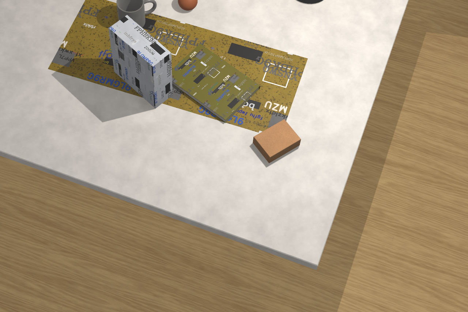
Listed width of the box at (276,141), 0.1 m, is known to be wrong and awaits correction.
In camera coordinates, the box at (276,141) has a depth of 2.09 m.
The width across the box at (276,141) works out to 0.11 m.
